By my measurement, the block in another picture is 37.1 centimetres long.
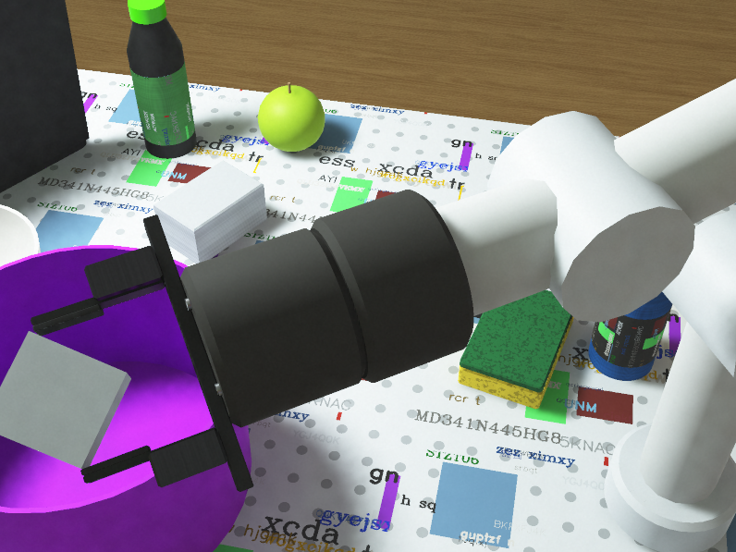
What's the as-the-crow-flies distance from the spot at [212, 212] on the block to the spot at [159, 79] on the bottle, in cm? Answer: Close to 13.8 centimetres.
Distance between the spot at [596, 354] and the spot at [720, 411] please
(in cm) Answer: About 18 centimetres apart.
